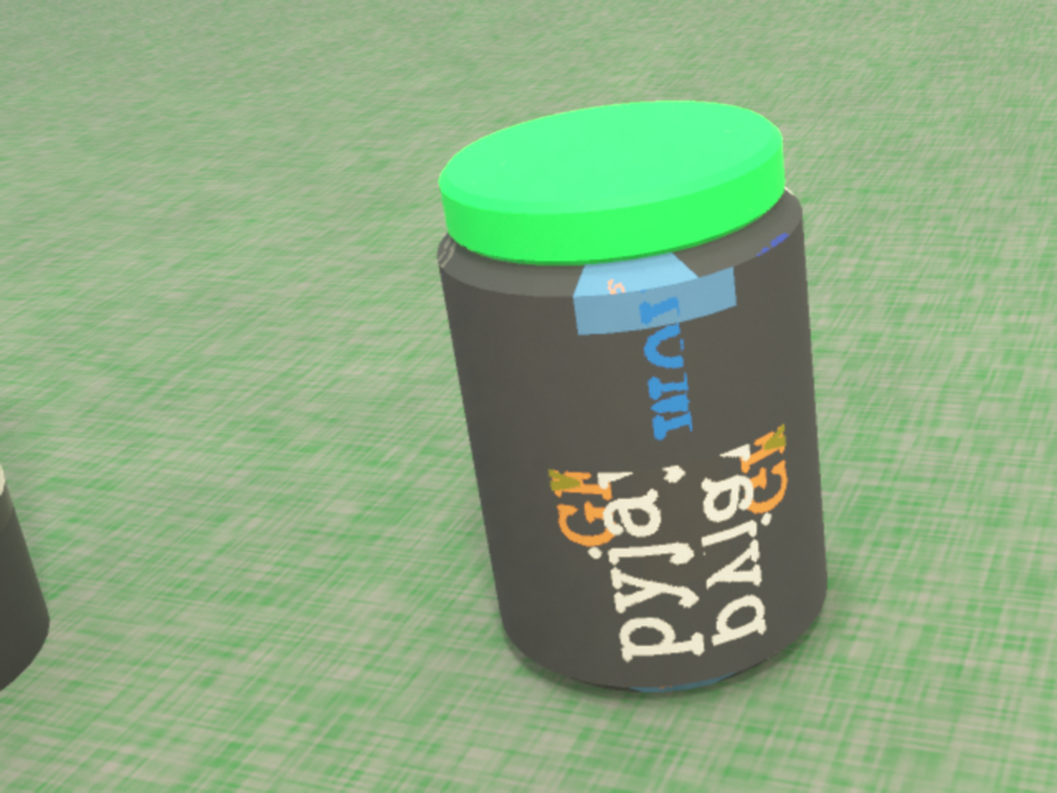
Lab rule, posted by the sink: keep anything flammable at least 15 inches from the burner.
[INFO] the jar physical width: 3.4 inches
